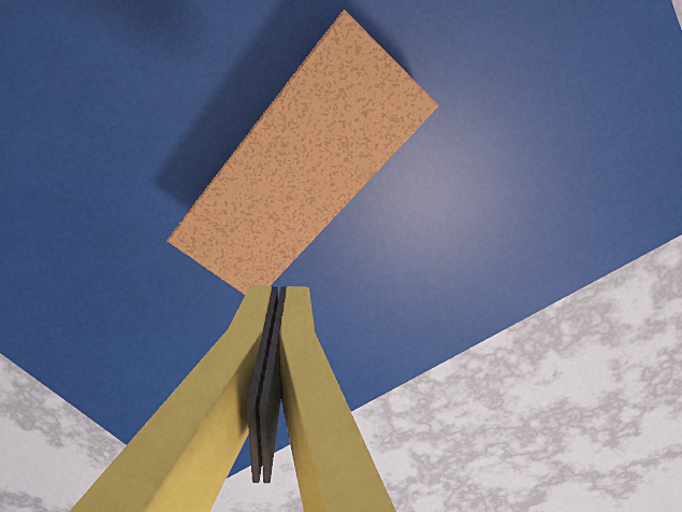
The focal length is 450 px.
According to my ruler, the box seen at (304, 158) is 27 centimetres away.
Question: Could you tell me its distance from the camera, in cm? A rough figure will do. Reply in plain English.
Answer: I'll go with the given 27 centimetres.

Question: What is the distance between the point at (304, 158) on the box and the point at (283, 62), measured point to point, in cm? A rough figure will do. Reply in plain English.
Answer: 8 centimetres

